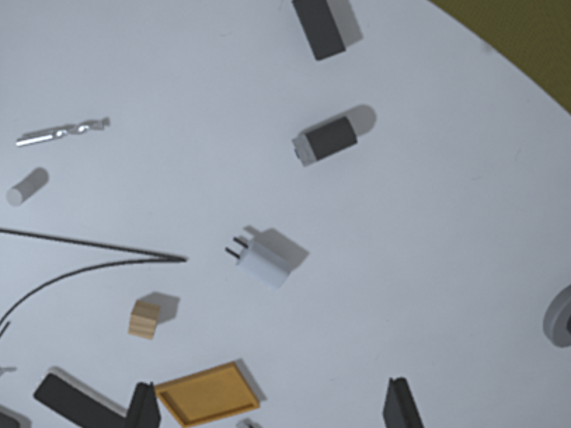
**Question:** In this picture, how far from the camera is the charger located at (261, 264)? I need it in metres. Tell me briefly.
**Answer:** Depth: 0.388 m.

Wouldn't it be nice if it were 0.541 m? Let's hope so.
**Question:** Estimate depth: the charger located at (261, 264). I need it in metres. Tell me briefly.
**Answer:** I'd estimate 0.388 m.

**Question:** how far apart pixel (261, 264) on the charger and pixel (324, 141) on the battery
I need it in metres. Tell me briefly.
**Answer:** That's roughly 0.122 m.

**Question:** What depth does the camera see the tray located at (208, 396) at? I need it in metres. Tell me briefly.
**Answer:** It's 0.472 m away.

